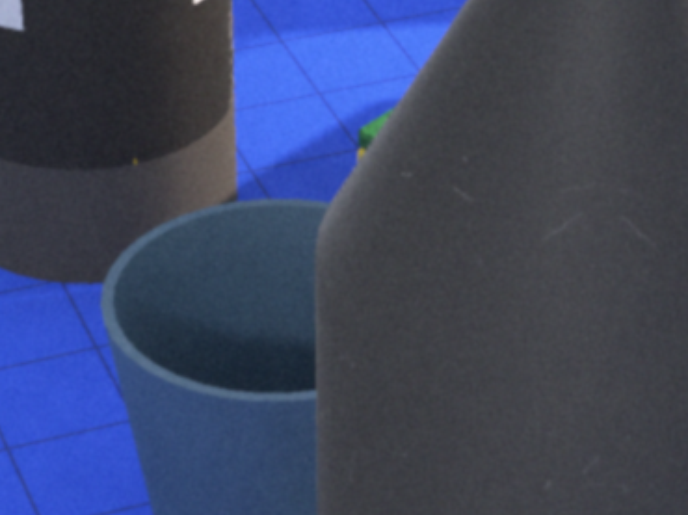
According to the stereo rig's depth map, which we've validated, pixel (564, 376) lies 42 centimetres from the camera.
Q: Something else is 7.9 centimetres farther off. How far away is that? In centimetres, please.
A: 49.9
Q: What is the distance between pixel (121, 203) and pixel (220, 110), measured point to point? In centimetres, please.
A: 4.2
